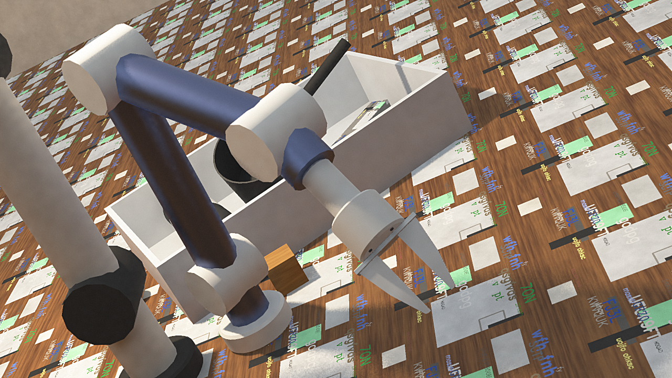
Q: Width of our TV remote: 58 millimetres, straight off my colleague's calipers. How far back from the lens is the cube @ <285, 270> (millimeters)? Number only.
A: 1499
